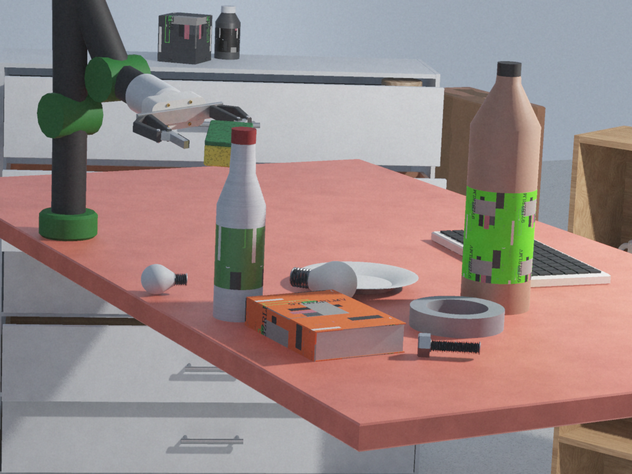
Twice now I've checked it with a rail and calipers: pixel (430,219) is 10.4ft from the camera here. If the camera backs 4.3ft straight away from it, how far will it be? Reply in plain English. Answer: Going by the figure you gave, it's 14.7ft.
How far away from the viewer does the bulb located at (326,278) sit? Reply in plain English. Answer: 8.5ft.
